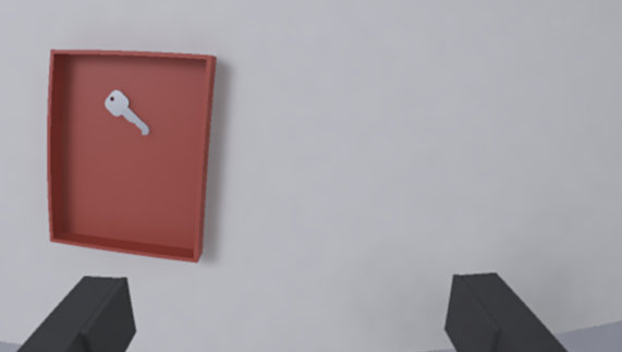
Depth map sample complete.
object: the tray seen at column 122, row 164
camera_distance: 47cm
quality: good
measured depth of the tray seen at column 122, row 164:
47cm.
